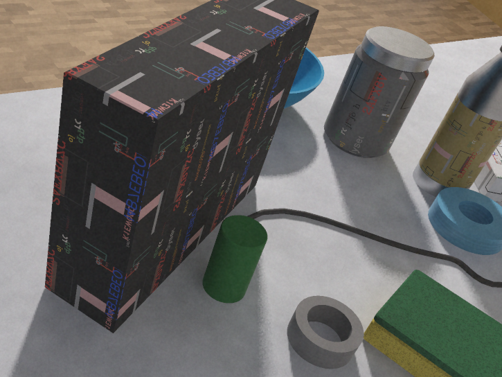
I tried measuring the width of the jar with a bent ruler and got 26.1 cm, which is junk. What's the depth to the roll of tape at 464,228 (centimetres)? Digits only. 54.1
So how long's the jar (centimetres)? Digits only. 12.8
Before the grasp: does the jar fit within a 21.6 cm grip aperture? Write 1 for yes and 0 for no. 1
